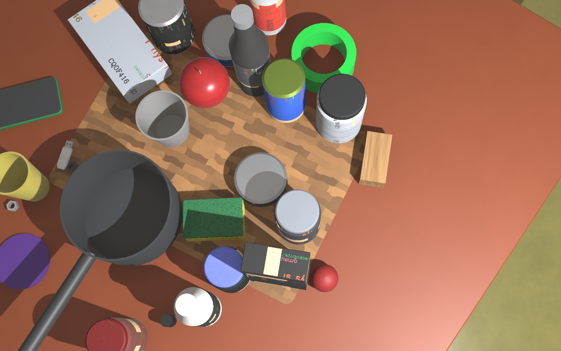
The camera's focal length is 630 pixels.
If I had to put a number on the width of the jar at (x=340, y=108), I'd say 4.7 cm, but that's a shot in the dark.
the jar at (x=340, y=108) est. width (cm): 7.2
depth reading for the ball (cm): 94.8
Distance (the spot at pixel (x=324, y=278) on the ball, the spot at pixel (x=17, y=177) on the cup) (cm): 52.7
